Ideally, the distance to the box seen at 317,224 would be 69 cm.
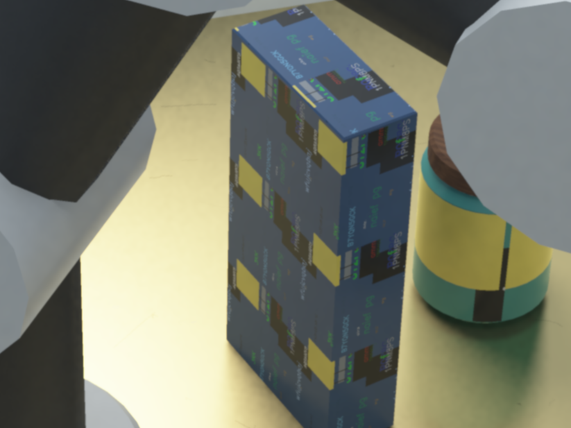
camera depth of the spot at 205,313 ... 128.3 cm
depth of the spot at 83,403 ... 113 cm
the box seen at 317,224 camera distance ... 113.9 cm
